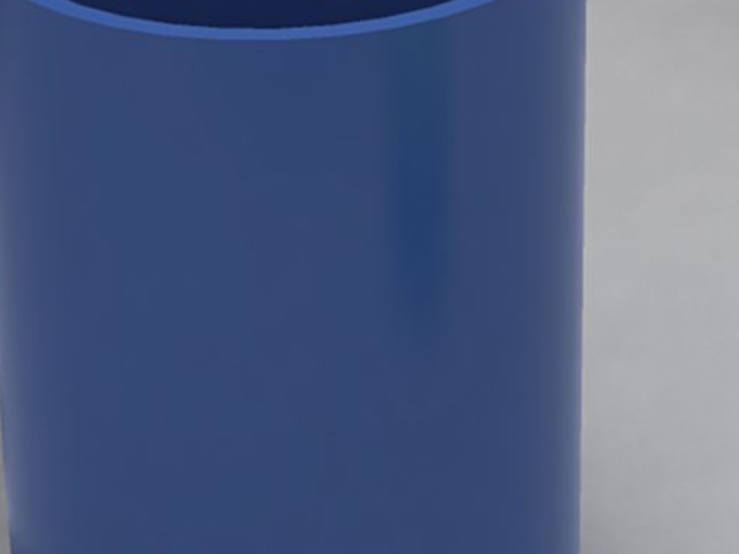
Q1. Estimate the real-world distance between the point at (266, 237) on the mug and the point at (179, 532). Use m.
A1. approximately 0.044 m

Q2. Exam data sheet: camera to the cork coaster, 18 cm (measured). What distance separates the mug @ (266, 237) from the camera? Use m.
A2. approximately 0.413 m

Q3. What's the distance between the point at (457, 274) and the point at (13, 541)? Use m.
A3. approximately 0.08 m

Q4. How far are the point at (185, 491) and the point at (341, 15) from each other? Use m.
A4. approximately 0.081 m

